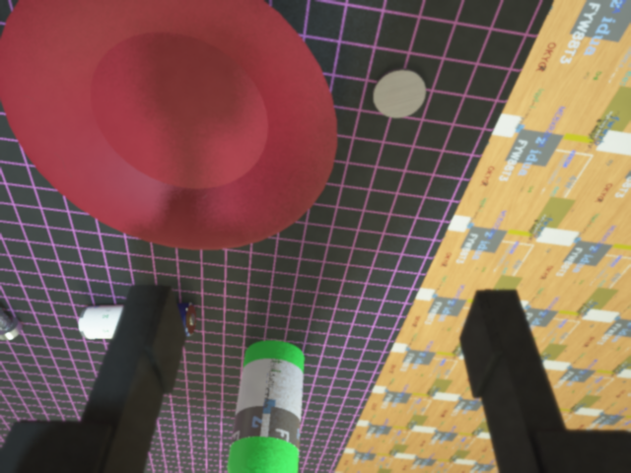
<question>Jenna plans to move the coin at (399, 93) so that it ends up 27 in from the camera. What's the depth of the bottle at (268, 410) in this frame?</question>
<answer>12.1 in.</answer>
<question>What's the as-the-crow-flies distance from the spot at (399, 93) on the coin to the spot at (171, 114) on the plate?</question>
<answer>4 in.</answer>
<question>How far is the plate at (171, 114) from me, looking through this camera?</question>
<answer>8.5 in.</answer>
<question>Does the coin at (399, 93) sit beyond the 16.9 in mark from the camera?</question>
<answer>Nope.</answer>
